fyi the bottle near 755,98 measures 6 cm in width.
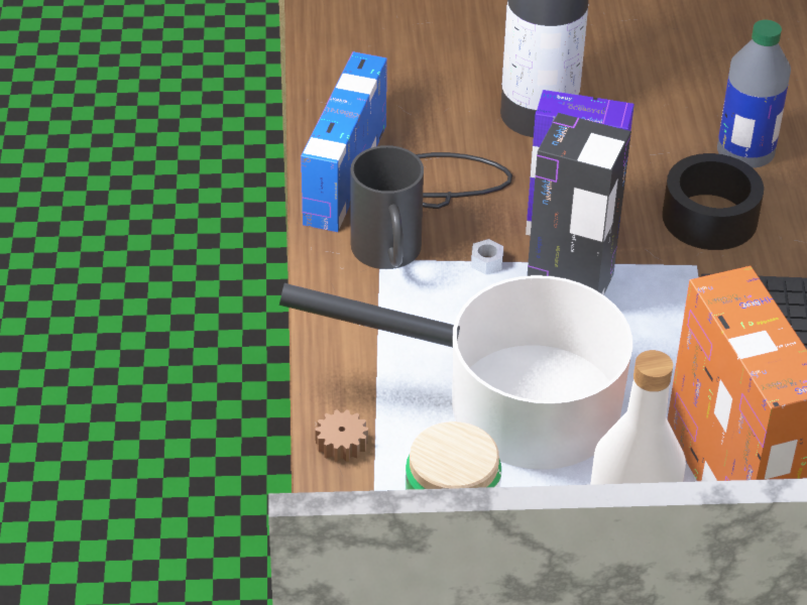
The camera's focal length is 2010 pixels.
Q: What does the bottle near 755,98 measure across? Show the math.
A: Actual span: about 6.0 cm (from the question)
So the width is 6.0 cm.
